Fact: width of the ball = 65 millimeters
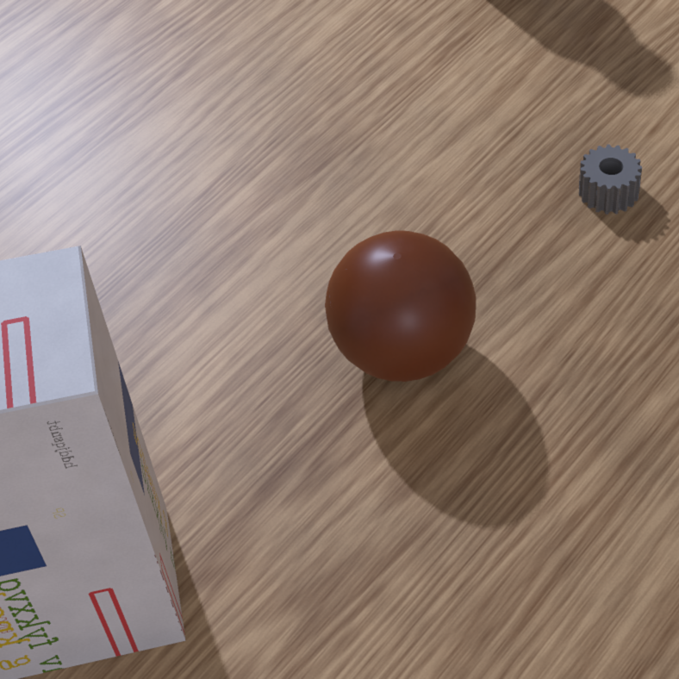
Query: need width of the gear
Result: 30 millimeters
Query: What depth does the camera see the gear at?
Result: 733 millimeters
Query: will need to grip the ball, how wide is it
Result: 65 millimeters
